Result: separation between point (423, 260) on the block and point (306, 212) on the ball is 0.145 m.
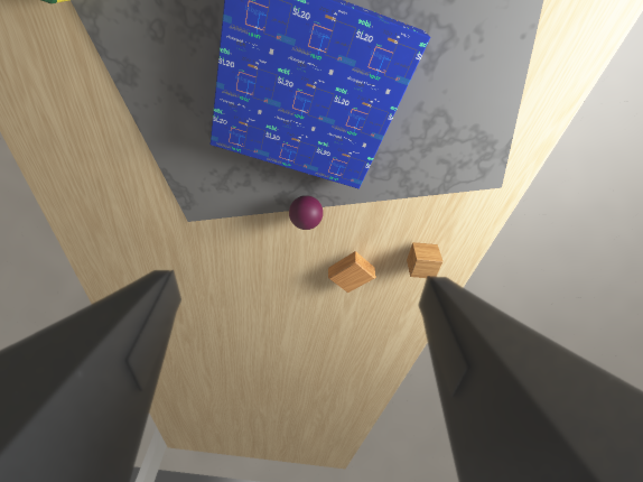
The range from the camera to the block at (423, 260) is 0.373 m.
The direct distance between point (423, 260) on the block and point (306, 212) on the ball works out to 0.145 m.
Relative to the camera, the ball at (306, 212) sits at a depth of 0.33 m.
